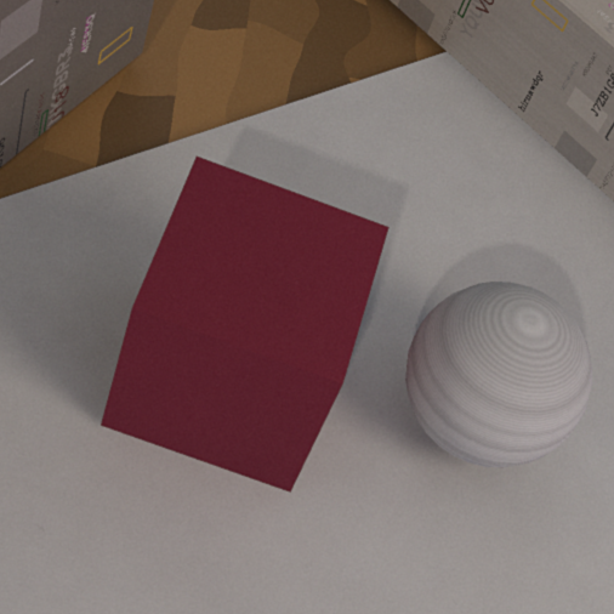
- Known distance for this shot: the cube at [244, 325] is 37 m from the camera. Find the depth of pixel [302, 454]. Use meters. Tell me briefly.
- Close to 0.331 m.
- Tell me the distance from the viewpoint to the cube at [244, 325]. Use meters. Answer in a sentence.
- That 37 m doesn't fit this picture. I'd estimate 0.312 m.
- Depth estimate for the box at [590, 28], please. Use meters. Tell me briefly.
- Approximately 0.402 m.
